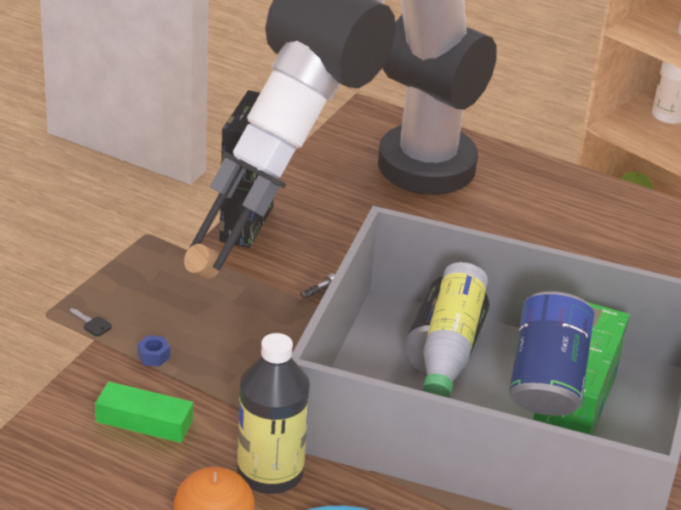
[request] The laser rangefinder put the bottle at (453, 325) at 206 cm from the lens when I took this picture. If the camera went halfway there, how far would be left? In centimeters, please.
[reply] 103 cm
